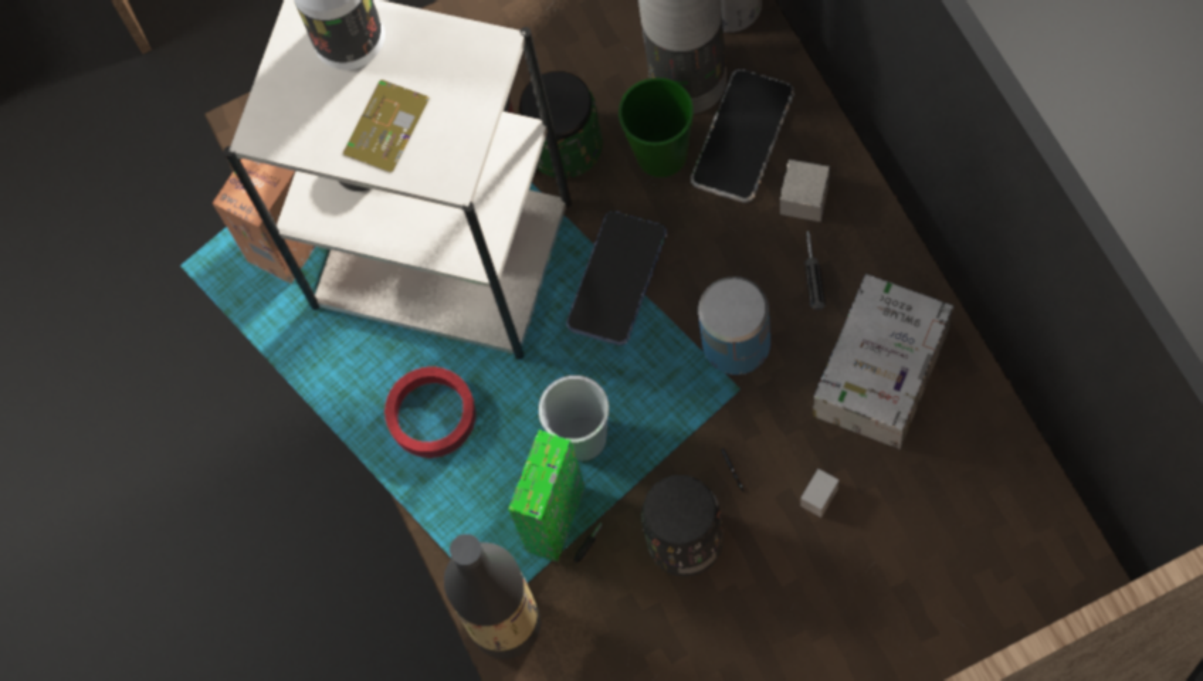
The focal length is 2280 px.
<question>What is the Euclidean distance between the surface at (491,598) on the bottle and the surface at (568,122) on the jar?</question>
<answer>57 centimetres.</answer>
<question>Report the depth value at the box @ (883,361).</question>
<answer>241 centimetres.</answer>
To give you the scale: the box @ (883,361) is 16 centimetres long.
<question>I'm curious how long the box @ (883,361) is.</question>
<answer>16 centimetres.</answer>
